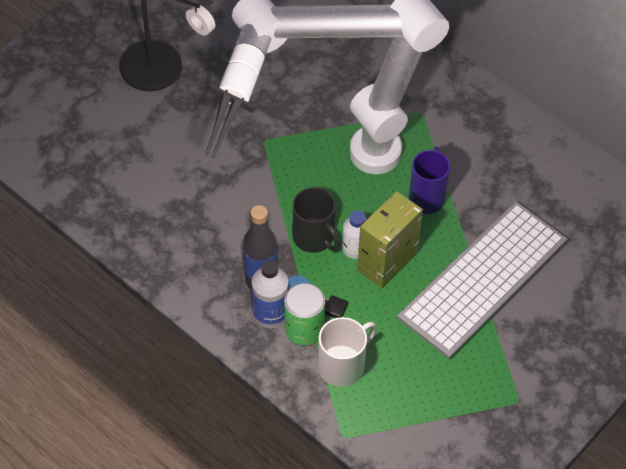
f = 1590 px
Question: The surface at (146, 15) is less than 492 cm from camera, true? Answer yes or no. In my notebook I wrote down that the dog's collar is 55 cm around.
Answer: yes

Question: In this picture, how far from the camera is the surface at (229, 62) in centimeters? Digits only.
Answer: 296

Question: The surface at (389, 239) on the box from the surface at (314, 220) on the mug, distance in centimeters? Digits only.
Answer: 25

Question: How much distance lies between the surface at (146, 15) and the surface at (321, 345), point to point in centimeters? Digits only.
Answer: 80

